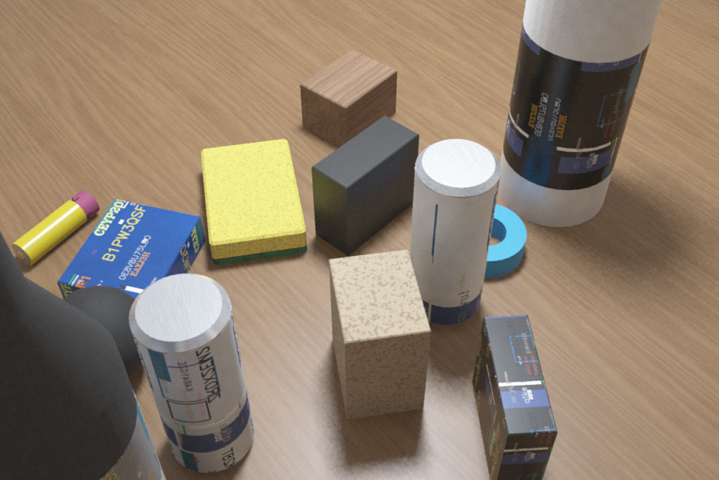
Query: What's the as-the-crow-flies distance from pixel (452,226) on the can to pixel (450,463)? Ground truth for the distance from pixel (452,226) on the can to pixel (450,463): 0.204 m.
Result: 0.204 m
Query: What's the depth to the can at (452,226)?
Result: 0.711 m
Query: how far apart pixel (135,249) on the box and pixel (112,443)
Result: 0.383 m
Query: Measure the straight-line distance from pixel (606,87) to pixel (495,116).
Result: 0.274 m
